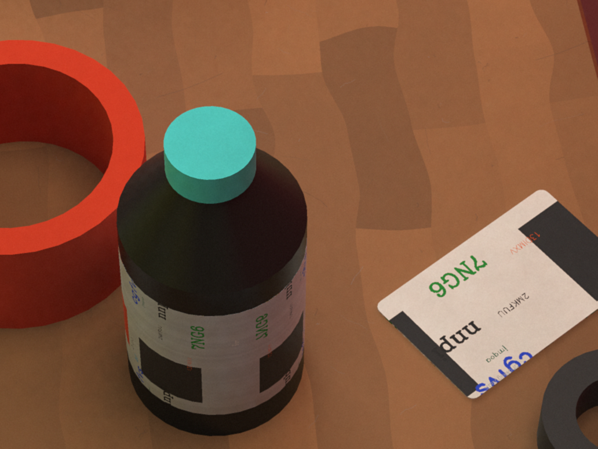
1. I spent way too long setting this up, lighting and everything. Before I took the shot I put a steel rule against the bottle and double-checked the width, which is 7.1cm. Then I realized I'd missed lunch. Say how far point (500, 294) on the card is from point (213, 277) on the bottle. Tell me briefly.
Straight line: 17.2cm.
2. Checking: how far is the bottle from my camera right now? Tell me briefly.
90.8cm from the camera.
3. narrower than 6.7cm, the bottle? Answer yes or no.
No
